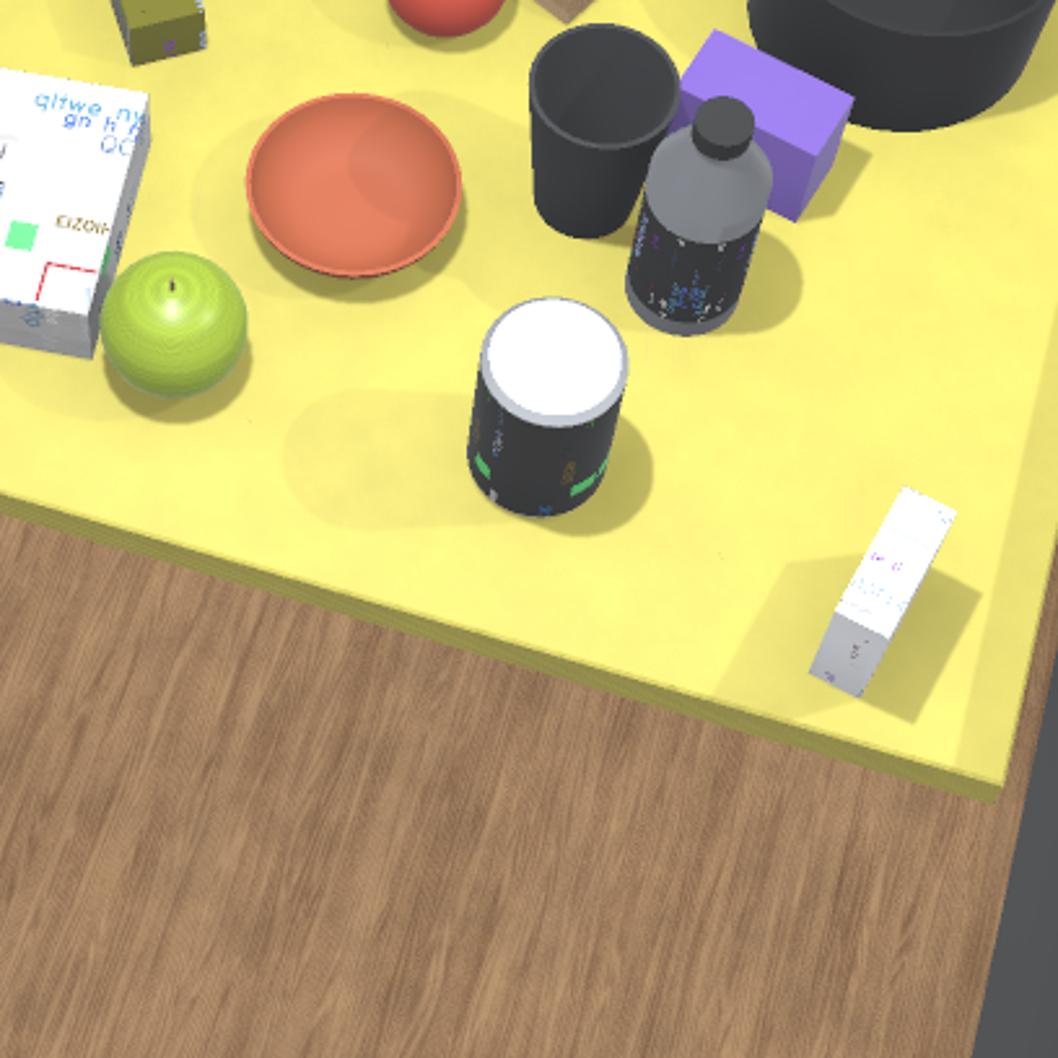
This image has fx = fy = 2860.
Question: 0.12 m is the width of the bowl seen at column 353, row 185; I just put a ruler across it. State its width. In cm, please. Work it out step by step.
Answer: Physical size ≈ 12.0 cm, as given
So the width is 12.0 cm.
